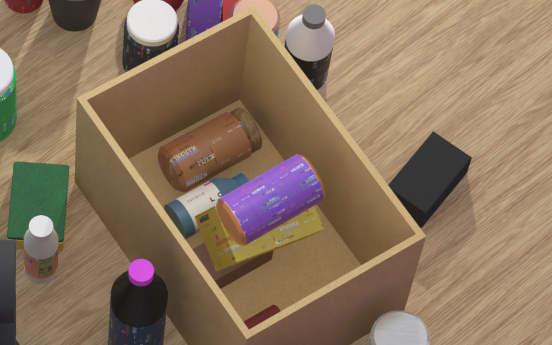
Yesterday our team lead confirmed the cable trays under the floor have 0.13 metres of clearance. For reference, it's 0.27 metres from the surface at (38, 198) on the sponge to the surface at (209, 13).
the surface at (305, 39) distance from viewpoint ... 2.73 metres
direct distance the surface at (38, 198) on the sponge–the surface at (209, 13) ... 0.27 metres
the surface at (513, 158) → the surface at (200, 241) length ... 0.36 metres
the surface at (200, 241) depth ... 2.73 metres
